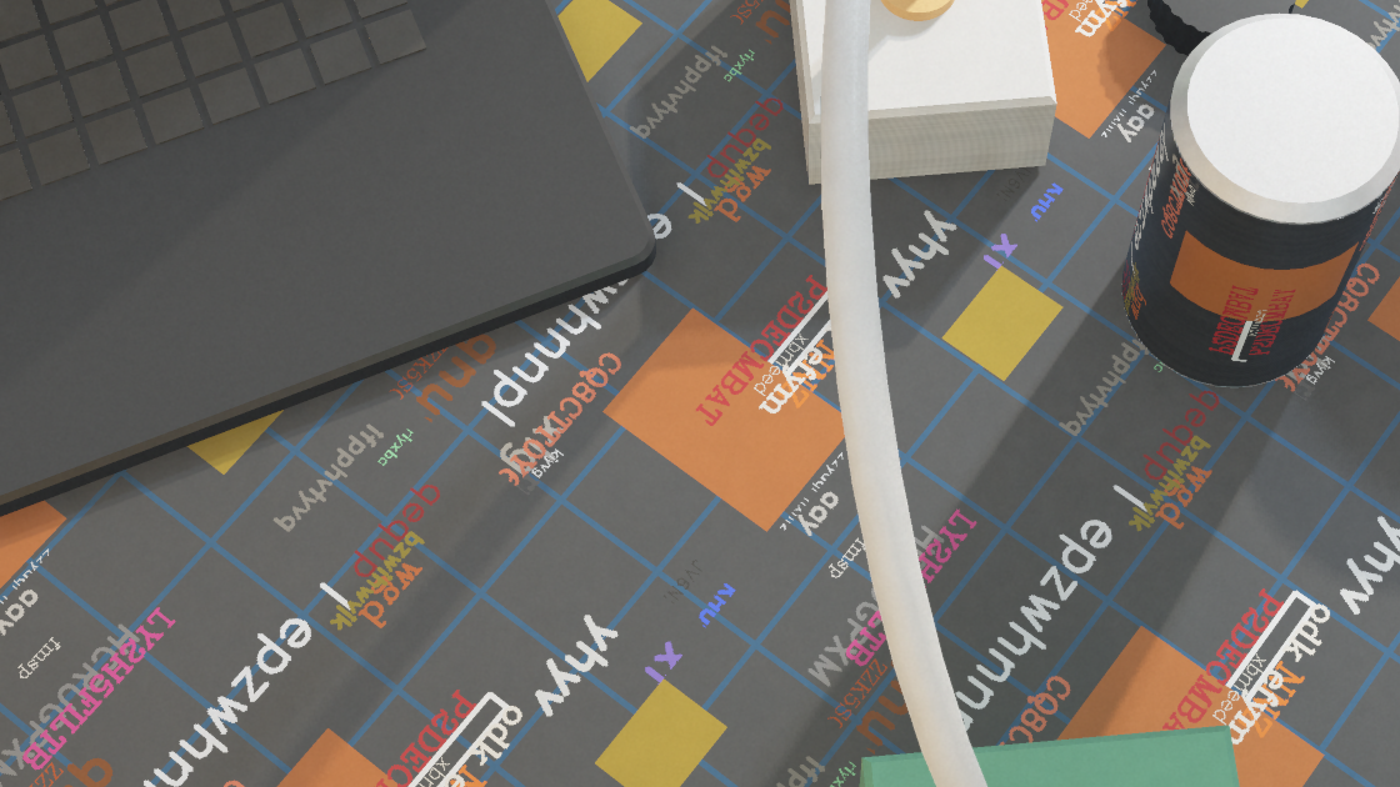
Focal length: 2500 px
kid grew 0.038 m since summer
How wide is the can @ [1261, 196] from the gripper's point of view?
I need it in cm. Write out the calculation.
Distance from the camera ≈ 70.4 cm
Opposite edges: (1155, 152), (1362, 248)
Span in the image = sqrt((1362 - 1155)^2 + (248 - 152)^2) = 228 px
True span = distance from the camera * span in the image / focal length = 70.4 * 228 / 2500 = 6.4 cm
